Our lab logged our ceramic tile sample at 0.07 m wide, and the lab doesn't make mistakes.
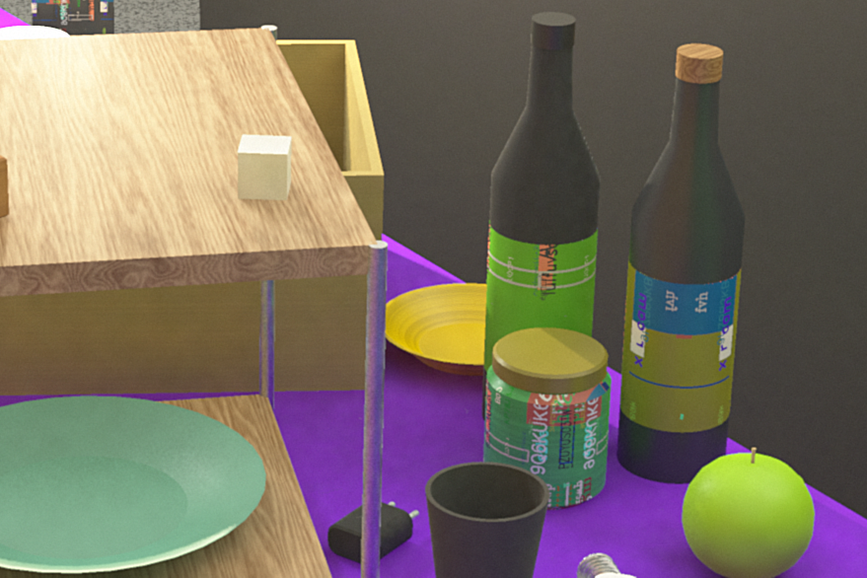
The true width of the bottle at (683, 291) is 0.08 m.
